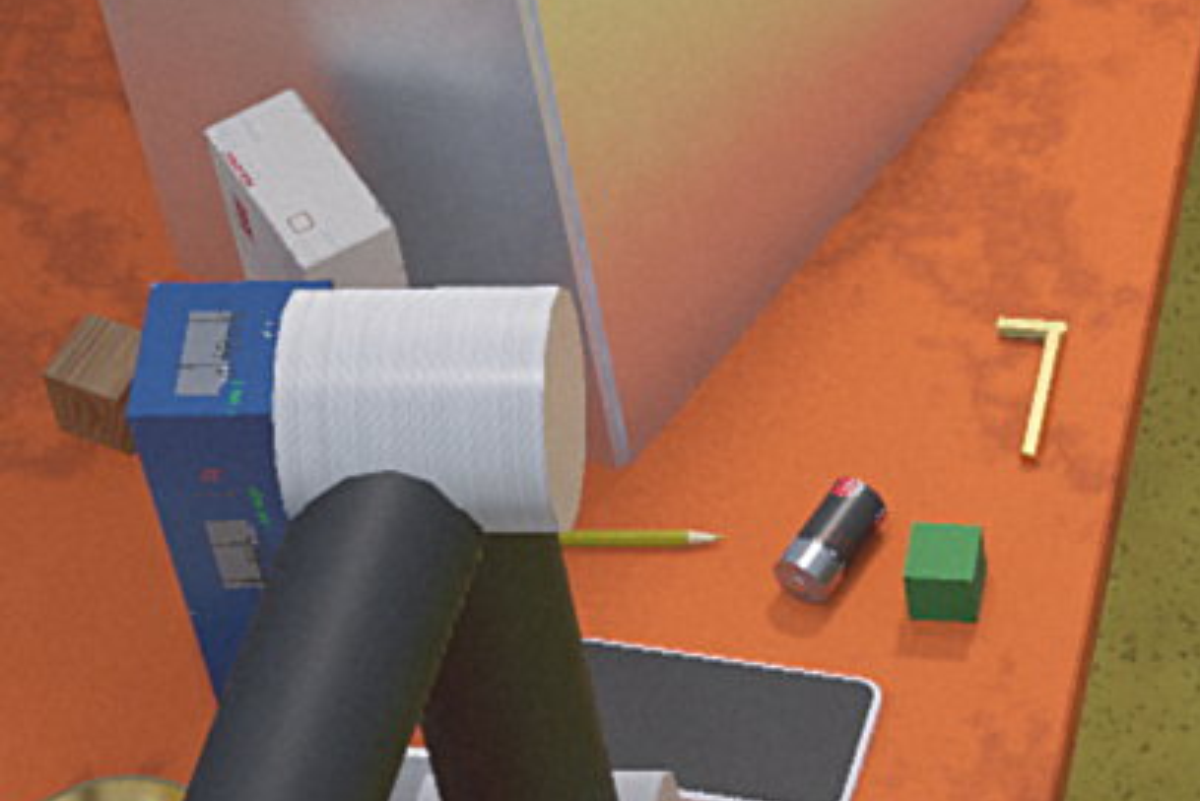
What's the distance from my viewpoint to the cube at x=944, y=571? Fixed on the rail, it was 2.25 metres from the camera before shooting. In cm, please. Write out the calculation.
Depth ≈ 225.0 cm (given)
No estimate is needed, so the answer is 225.0 cm.
